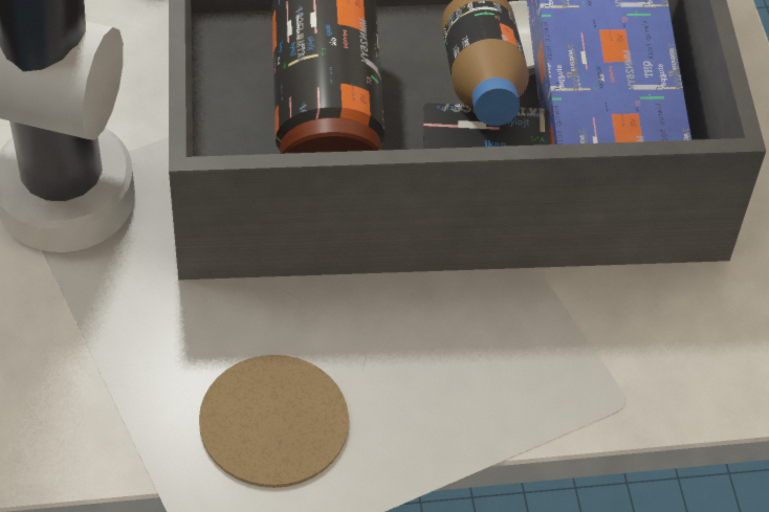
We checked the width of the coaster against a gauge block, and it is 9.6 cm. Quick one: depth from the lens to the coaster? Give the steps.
Physical span = 9.6 cm (as stated)
Opposite edges: (199, 421), (348, 421)
Span in pixels = 348 - 199 = 149 px
Focal length ≈ 1790 px
Distance = focal length × physical span / span in pixels = 1790 × 9.6 / 149 = 115.3 cm
